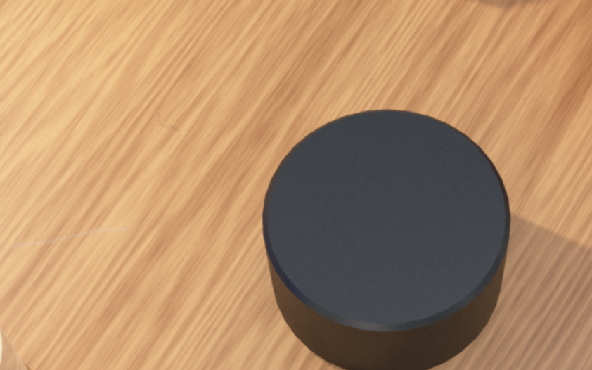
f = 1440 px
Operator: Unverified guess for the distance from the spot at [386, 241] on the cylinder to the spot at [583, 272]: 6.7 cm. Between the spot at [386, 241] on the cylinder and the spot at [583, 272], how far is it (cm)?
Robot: 5.2
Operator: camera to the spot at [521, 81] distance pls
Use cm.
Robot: 34.4
